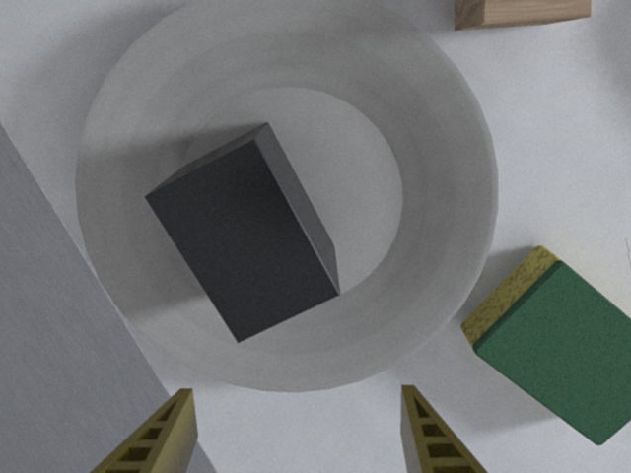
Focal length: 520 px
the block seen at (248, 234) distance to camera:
20 centimetres.
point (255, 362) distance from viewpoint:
28 centimetres.
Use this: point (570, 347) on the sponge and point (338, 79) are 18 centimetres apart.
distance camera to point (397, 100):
25 centimetres.
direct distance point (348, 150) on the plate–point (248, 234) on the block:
8 centimetres.
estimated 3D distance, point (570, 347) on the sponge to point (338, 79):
18 centimetres.
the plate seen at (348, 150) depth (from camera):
26 centimetres.
